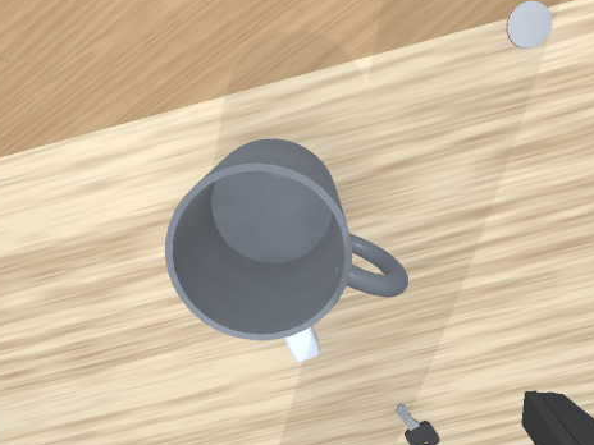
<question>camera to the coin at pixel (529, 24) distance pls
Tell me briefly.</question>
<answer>It's about 0.272 m away.</answer>
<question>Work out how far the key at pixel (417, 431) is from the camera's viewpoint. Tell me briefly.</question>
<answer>Maybe 0.337 m.</answer>
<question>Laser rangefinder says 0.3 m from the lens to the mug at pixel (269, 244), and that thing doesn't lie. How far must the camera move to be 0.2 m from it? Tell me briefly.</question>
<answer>Going by the figure you gave, it's 0.1 m.</answer>
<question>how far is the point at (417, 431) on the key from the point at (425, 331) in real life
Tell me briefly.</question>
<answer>0.071 m</answer>
